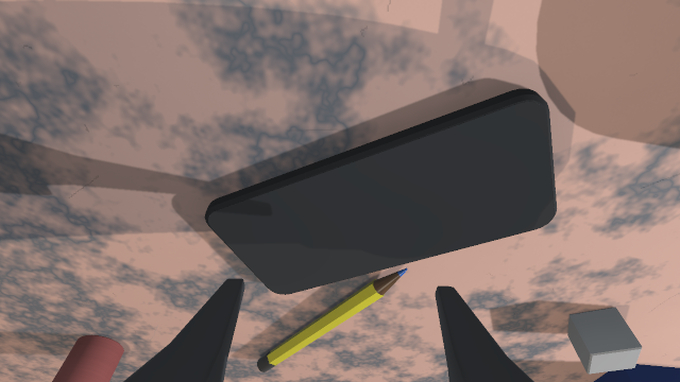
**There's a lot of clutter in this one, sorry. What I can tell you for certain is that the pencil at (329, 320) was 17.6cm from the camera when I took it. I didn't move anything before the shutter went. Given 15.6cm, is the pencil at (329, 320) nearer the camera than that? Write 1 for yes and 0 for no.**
0

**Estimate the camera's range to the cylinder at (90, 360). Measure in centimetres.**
19.1cm.

